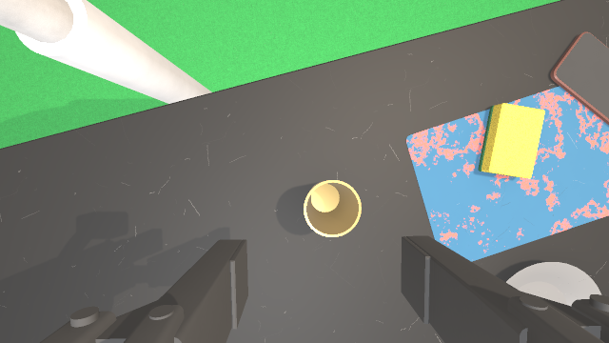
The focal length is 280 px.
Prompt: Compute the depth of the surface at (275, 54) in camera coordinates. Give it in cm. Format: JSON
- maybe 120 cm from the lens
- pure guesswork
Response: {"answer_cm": 109.5}

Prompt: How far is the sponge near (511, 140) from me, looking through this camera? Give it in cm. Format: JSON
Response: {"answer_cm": 37.3}

